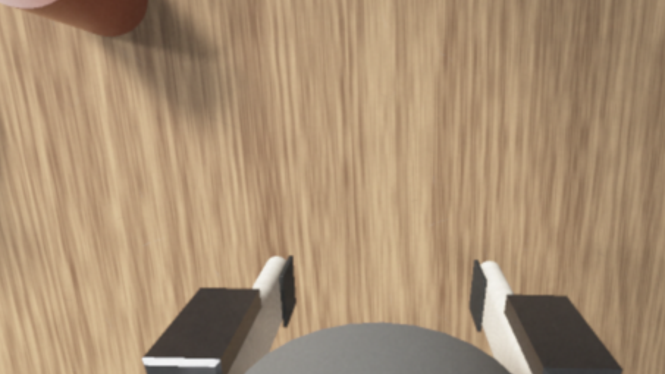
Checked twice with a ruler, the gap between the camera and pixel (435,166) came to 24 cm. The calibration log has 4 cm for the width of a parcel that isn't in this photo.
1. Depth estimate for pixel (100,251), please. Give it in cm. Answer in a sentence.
In camera coordinates, pixel (100,251) has a depth of 25 cm.
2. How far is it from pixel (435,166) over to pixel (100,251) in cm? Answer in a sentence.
The 3D distance between pixel (435,166) and pixel (100,251) comes to 22 cm.
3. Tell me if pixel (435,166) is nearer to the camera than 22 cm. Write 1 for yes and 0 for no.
0
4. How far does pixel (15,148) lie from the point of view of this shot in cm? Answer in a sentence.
The distance between the lens and pixel (15,148) is 24 cm.
